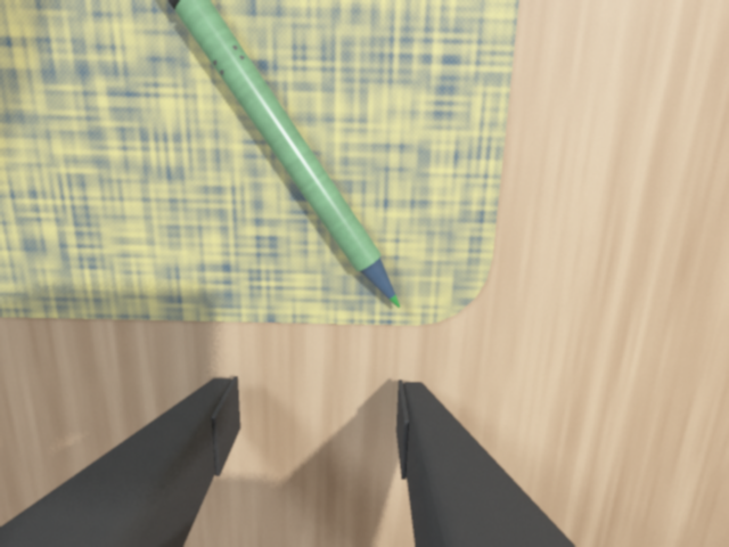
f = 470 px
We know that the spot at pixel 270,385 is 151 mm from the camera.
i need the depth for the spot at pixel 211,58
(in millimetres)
116
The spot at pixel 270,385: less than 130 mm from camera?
no
